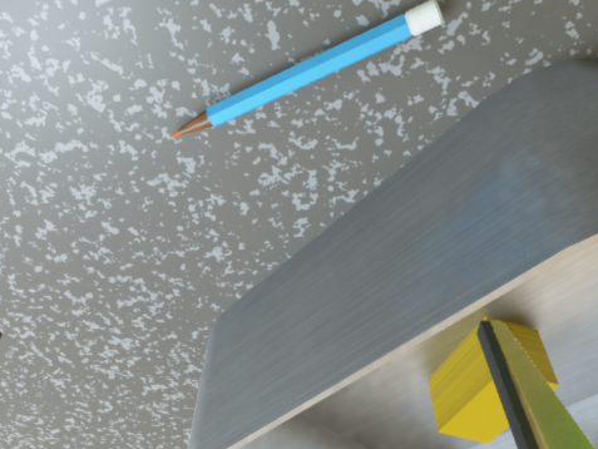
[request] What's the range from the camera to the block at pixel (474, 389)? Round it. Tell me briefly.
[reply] About 11 inches.
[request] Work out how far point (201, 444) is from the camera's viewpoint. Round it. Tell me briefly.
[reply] I'd estimate 10 inches.
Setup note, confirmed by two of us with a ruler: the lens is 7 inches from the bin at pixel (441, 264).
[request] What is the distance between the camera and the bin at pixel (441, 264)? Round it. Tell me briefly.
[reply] It's 7 inches.
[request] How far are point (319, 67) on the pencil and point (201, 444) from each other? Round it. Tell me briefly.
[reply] I get 6 inches.
